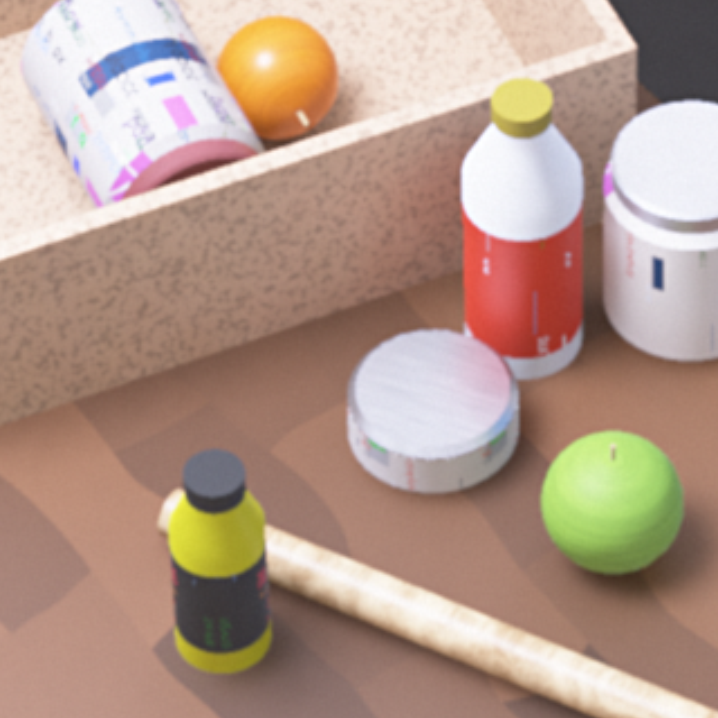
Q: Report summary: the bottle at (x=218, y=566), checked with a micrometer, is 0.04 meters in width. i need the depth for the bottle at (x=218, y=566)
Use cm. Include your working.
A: Physical span: about 4.0 cm, as given
Edge pixels: (170, 563), (266, 558)
Apparent span = sqrt((266 - 170)^2 + (563 - 558)^2) = 96 px
Focal length: about 7130 px
Depth = focal length * physical span / apparent span = 7130 * 4.0 / 96 = 297.1 cm
